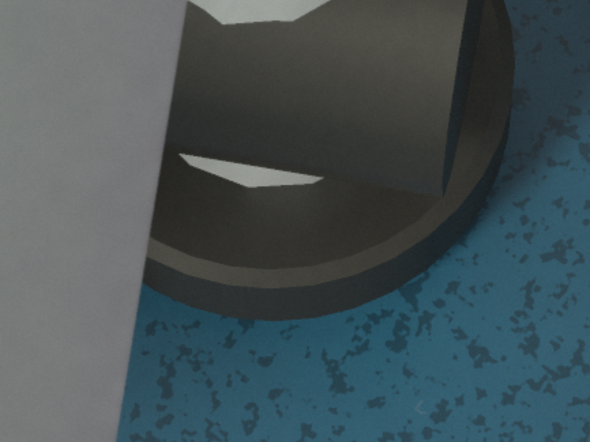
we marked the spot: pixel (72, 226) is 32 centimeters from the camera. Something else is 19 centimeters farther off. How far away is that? 51 centimeters
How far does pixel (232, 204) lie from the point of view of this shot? 90 centimeters
